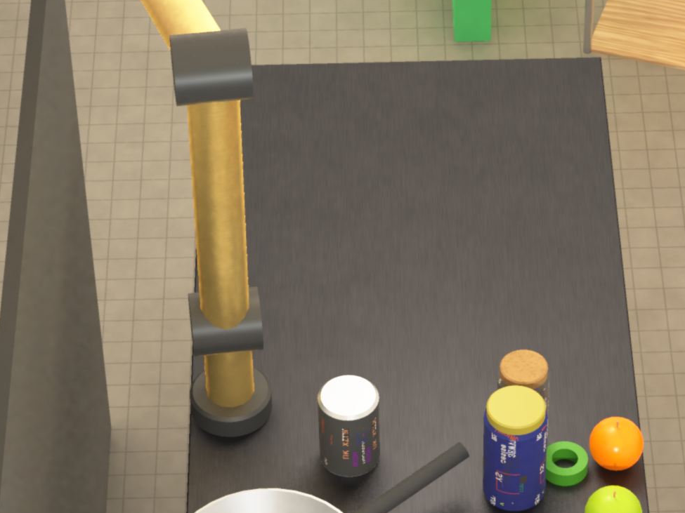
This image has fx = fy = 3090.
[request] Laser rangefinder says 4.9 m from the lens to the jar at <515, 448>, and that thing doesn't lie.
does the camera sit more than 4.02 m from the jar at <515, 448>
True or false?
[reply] true
